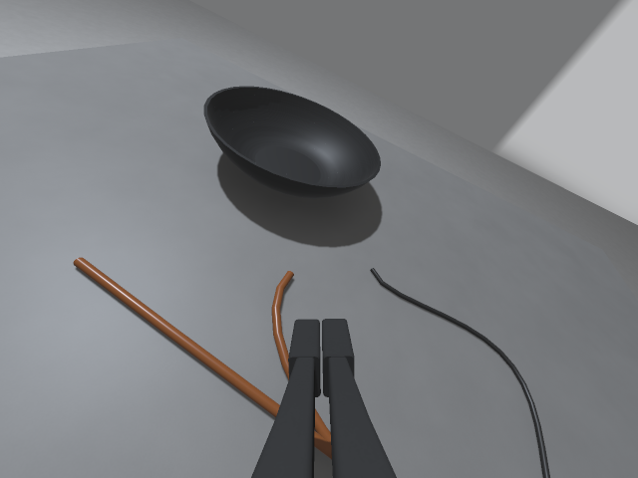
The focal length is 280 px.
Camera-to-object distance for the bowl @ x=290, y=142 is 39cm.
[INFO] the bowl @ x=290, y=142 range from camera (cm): 39
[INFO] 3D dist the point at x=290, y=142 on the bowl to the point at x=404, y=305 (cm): 26.1
